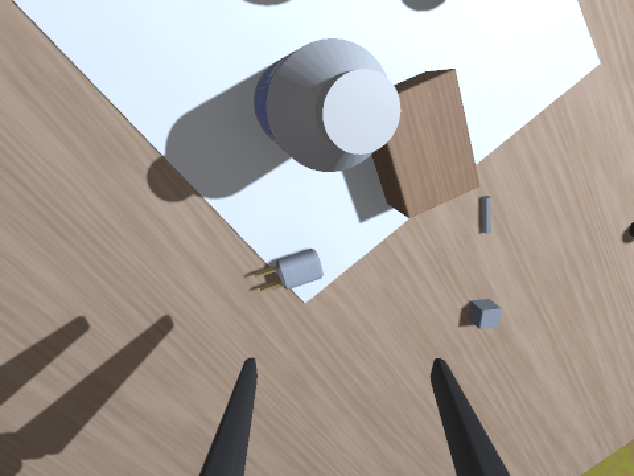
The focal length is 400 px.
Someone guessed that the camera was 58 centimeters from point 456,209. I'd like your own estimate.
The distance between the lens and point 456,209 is 33 centimeters.
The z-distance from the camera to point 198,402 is 34 centimeters.
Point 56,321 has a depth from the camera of 29 centimeters.
